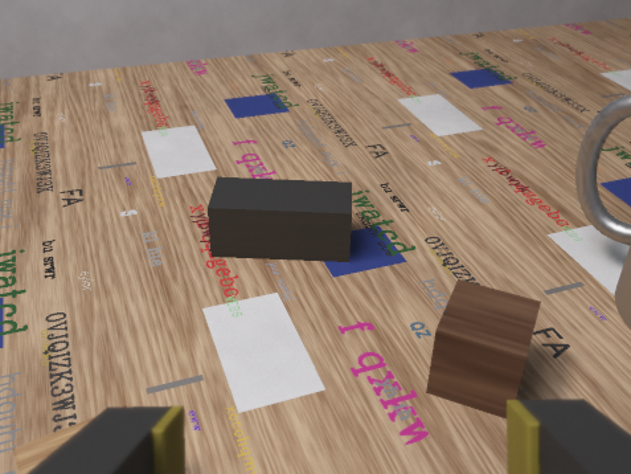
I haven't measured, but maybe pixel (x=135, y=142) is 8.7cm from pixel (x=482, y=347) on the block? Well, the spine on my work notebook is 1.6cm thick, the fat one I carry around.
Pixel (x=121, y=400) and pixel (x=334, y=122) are 26.8cm apart.
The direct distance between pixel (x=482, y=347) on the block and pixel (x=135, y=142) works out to 28.3cm.
